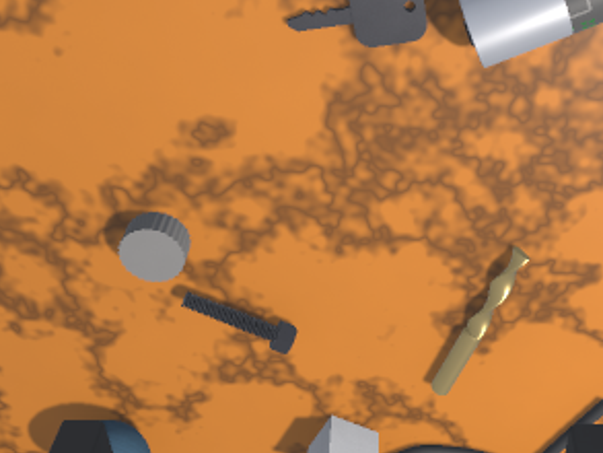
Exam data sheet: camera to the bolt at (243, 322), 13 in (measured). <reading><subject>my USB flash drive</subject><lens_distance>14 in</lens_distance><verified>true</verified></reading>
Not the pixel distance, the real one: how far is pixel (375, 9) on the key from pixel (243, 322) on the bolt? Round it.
Roughly 5 in
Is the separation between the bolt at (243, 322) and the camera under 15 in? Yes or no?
Yes
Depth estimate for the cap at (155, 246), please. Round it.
Roughly 12 in
